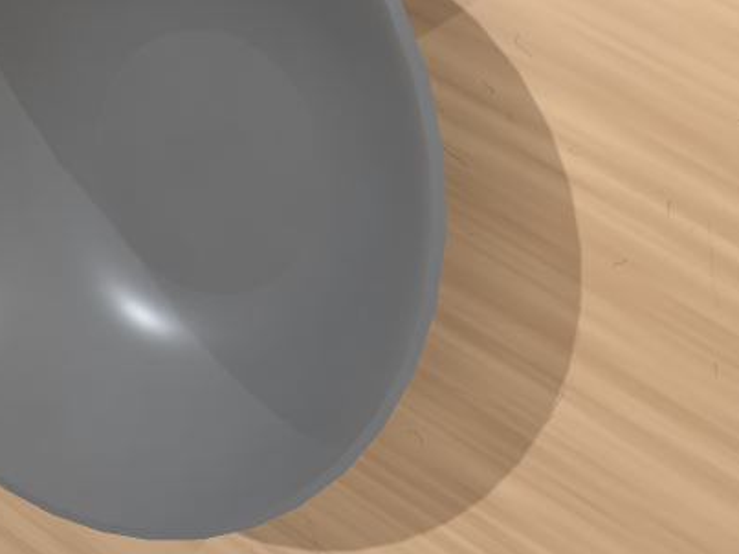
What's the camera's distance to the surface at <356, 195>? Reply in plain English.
The camera depth at the surface at <356, 195> is 9.1 inches.
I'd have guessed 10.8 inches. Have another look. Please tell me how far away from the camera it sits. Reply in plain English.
Along the camera's viewing axis, the surface at <356, 195> is 9.1 inches out.
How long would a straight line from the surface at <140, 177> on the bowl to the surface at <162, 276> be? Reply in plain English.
In the real scene, the surface at <140, 177> on the bowl and the surface at <162, 276> are separated by 1.2 inches, point to point.
